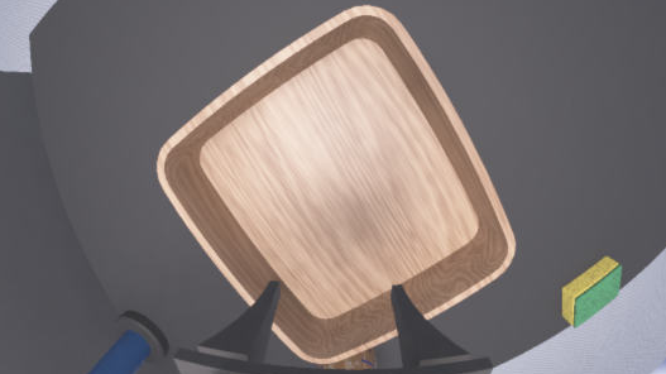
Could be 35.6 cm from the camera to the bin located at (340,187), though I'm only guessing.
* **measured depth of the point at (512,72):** 23.4 cm
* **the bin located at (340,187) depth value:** 26.5 cm
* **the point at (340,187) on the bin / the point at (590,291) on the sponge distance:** 34.7 cm
